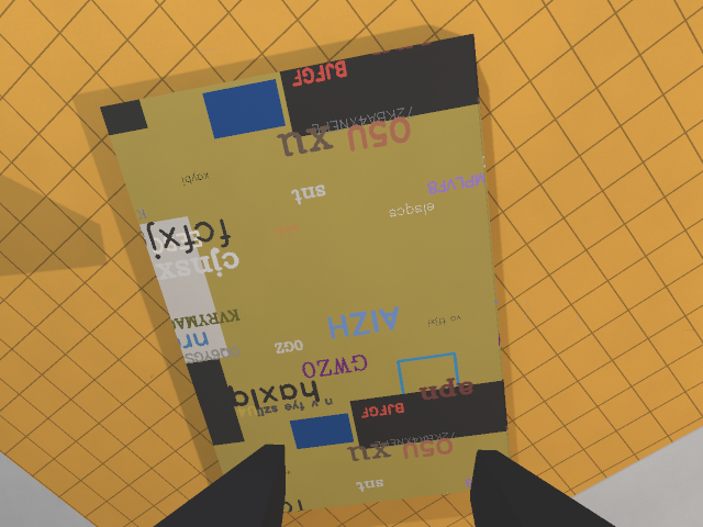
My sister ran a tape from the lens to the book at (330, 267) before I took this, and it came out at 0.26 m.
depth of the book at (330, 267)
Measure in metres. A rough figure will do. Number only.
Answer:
0.26
